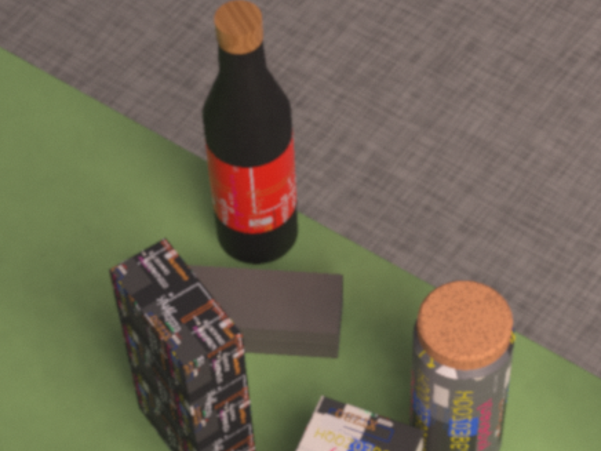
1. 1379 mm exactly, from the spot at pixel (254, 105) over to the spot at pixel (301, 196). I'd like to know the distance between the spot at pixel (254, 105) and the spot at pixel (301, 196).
Straight line: 1379 mm.
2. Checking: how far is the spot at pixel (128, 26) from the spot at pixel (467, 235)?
705 mm
